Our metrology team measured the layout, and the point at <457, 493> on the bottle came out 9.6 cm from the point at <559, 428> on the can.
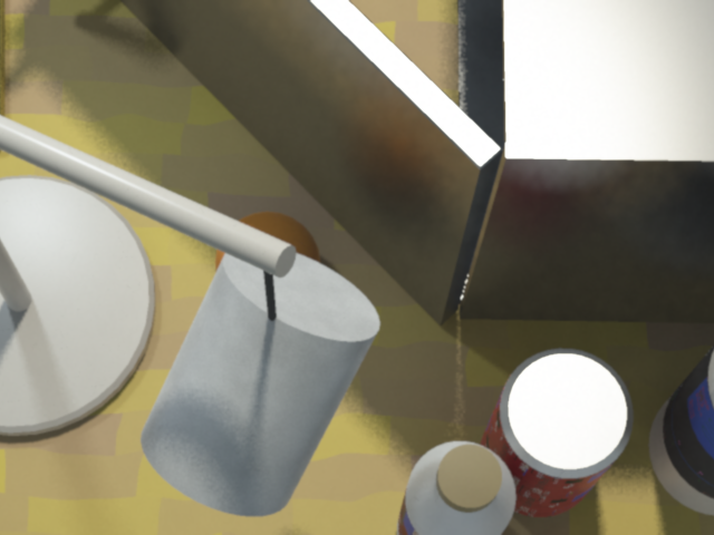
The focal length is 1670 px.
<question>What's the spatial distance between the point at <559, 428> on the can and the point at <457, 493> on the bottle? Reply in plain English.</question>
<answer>From the point at <559, 428> on the can to the point at <457, 493> on the bottle it is 9.6 cm.</answer>
